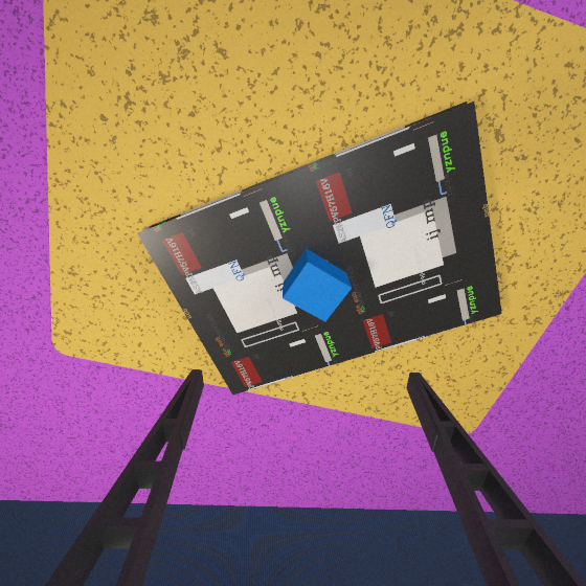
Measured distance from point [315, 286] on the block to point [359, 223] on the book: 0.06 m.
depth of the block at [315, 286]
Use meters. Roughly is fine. about 0.27 m
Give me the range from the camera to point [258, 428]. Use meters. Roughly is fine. about 0.4 m
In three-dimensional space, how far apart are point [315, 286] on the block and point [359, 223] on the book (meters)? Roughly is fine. 0.06 m
